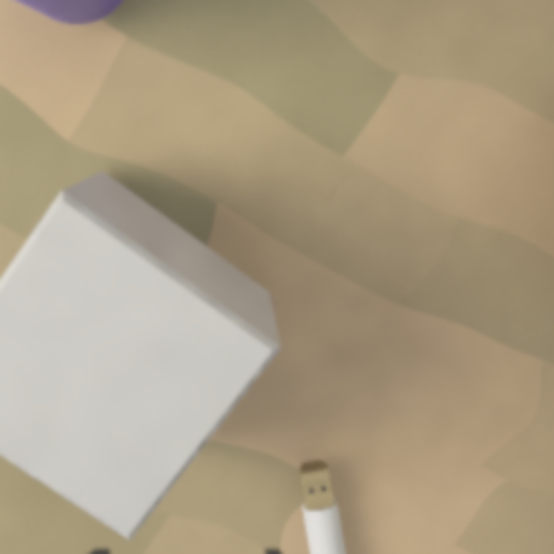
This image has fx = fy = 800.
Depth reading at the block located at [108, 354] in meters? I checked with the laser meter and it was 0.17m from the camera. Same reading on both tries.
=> The camera is 0.17m from the block located at [108, 354].
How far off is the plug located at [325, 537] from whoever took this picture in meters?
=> It's 0.233m away.
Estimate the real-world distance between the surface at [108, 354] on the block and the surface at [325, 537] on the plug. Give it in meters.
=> It comes to 0.099m.
